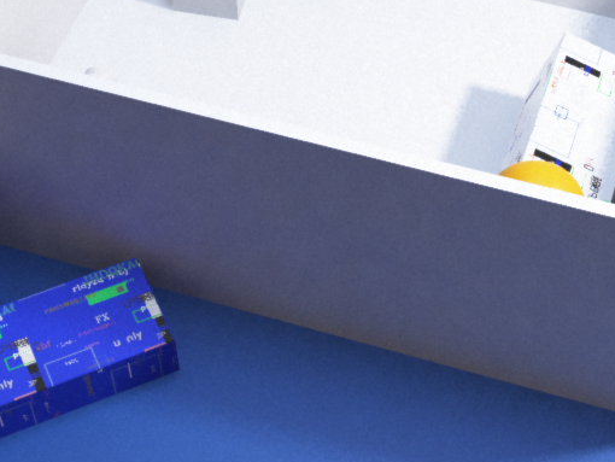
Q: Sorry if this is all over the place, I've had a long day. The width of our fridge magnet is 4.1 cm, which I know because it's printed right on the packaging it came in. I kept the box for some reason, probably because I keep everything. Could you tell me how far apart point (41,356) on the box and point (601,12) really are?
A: The distance is about 58.5 cm.
